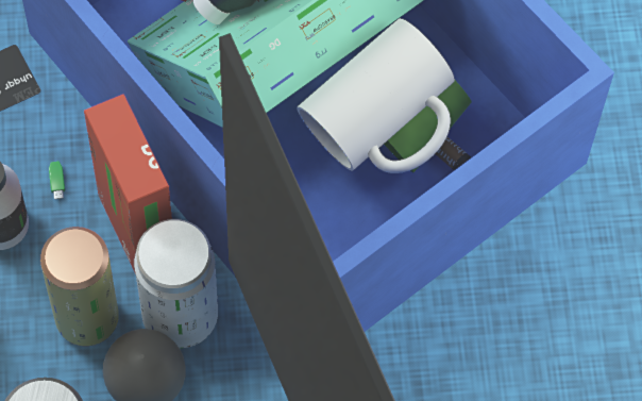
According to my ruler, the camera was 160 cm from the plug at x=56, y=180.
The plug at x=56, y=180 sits 160 cm from the camera.
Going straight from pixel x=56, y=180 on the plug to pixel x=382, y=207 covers 24 cm.
